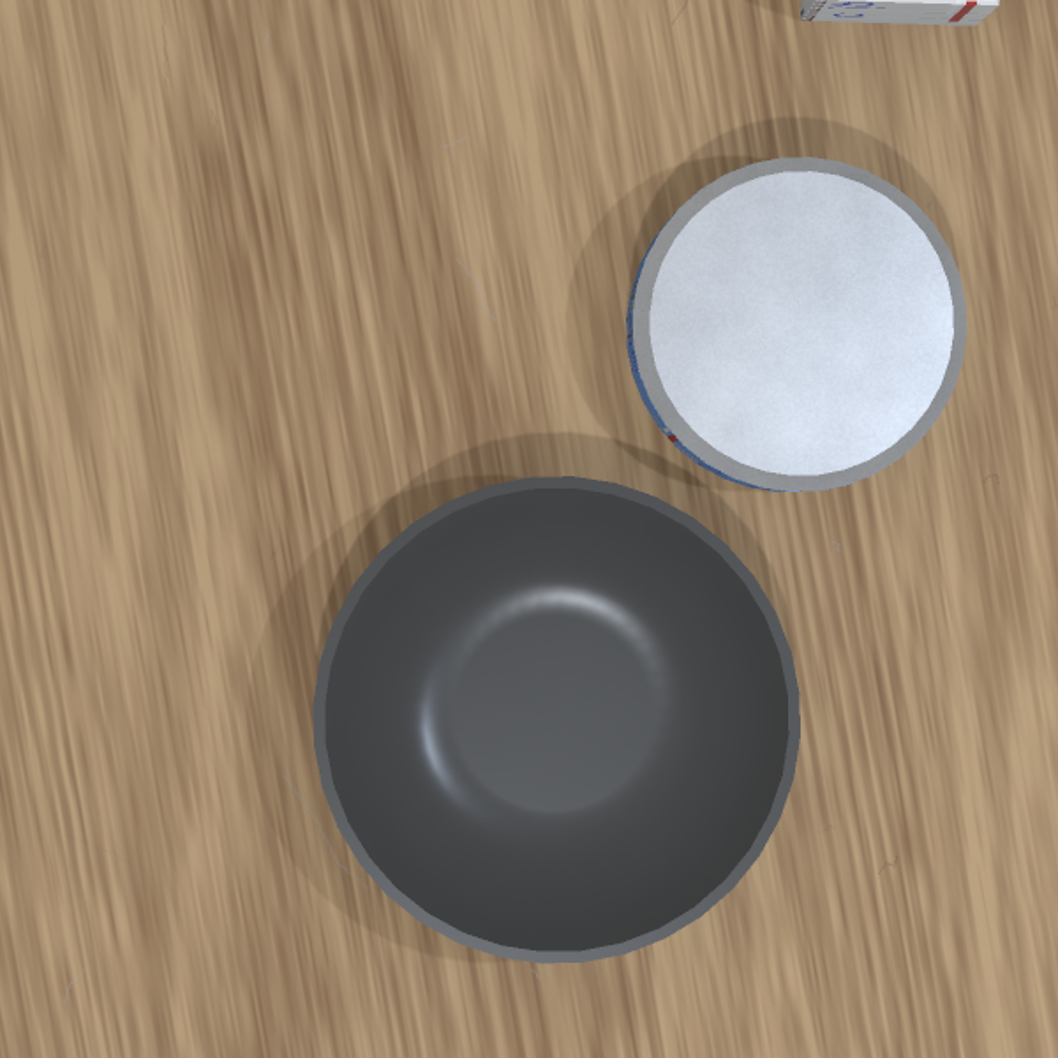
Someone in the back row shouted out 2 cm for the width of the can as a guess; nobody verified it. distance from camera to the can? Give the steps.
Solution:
Actual size ≈ 8.6 cm
Endpoints: (626, 324), (965, 324)
Size in the image = 965 - 626 = 339 px
Focal length ≈ 3330 px
Distance from the camera = focal length × actual size / size in the image = 3330 × 8.6 / 339 = 84.5 cm
